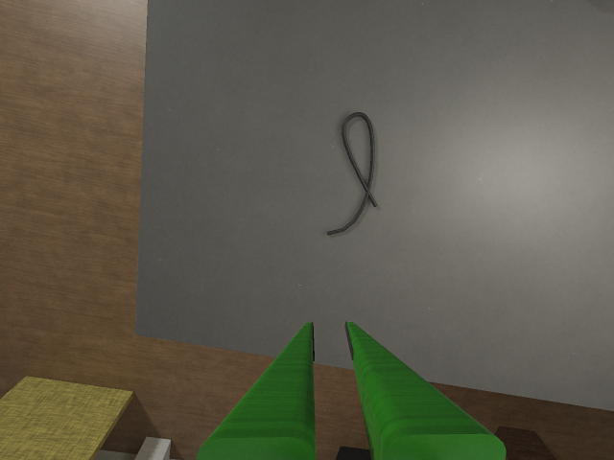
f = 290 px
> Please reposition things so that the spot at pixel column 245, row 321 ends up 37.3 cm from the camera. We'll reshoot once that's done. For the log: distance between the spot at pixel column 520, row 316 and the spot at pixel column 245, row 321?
Roughly 47.5 cm.
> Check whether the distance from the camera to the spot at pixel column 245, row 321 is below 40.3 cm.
nope
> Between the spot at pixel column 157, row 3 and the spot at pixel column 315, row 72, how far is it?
I get 20.5 cm.
